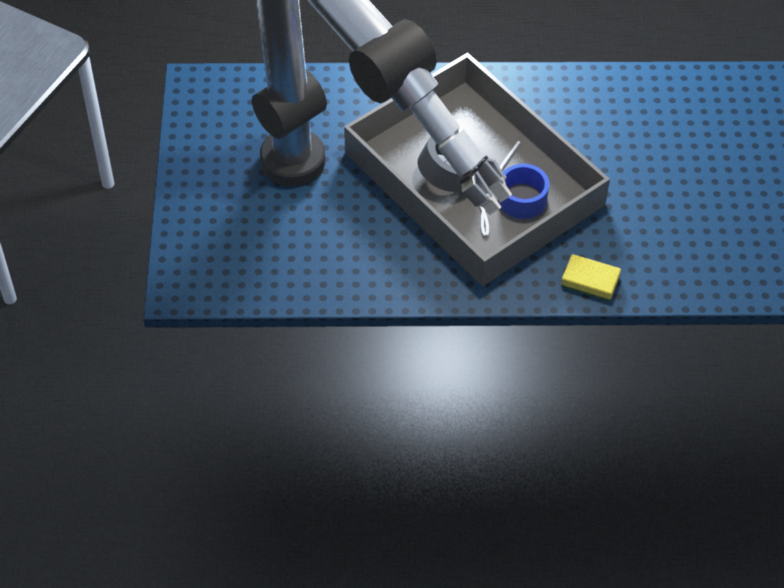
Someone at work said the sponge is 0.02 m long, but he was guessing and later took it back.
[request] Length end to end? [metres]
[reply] roughly 0.09 m
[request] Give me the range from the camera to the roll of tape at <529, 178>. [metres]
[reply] roughly 3.17 m
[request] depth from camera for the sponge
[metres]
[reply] roughly 3.03 m
